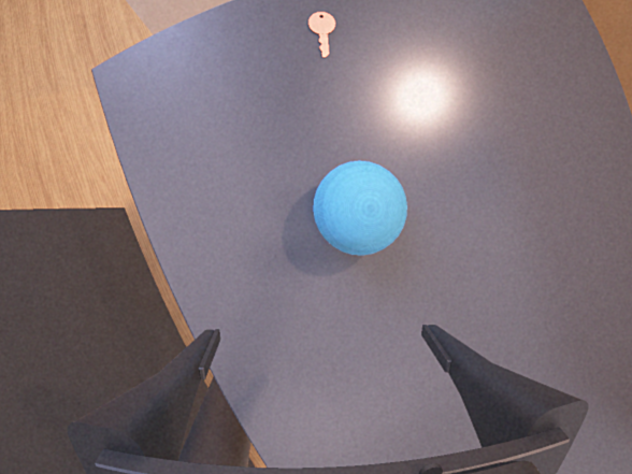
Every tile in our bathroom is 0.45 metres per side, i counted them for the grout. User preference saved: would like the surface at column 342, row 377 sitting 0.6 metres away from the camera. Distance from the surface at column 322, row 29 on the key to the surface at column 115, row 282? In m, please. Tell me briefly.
~0.77 metres

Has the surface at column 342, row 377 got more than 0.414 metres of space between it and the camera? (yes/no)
no

